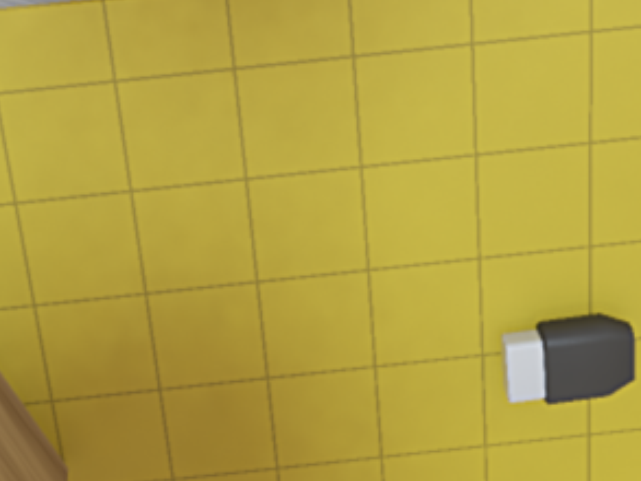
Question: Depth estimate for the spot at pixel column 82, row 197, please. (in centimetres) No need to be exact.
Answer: 28 cm.

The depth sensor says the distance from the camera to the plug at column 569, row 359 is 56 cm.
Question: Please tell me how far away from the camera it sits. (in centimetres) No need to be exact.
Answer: 56 cm.

